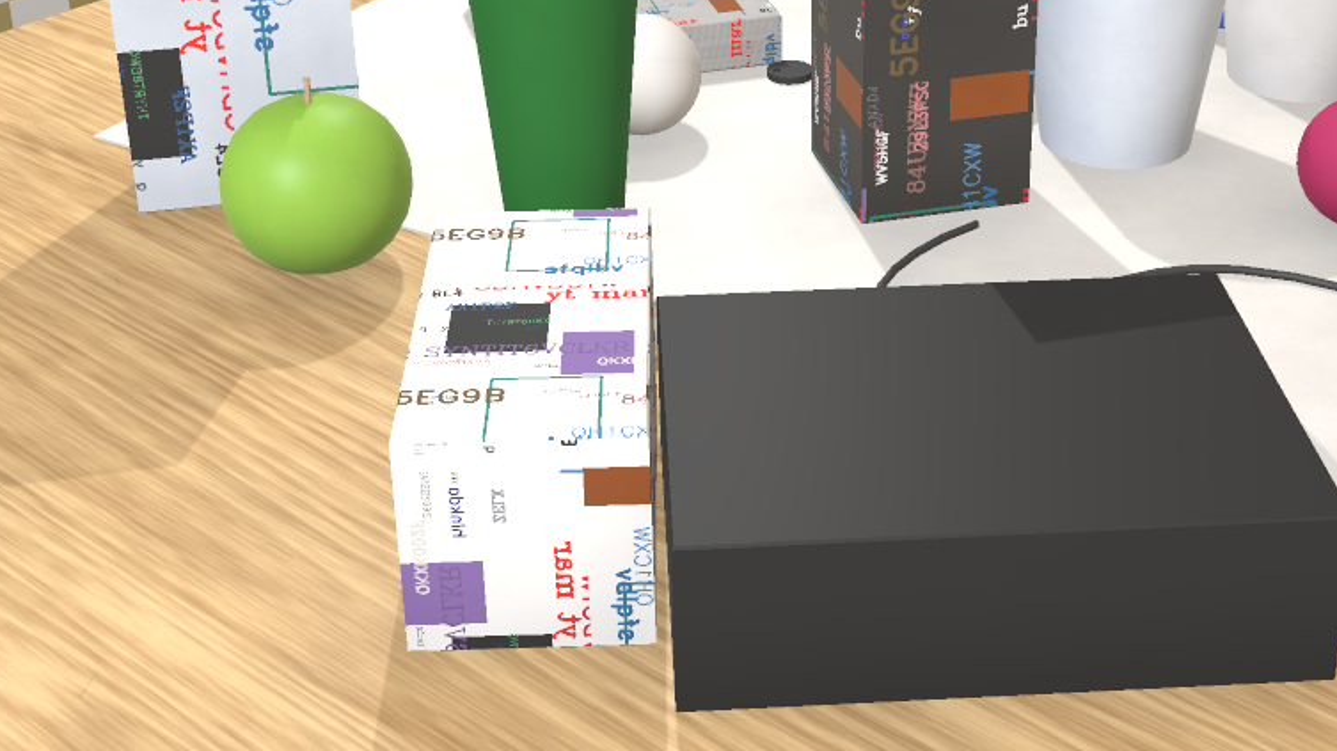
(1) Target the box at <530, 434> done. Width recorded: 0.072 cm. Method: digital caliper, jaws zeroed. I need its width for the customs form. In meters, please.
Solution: I think there's been a mix-up: it looks like 0.072 metres, not 0.072 cm.
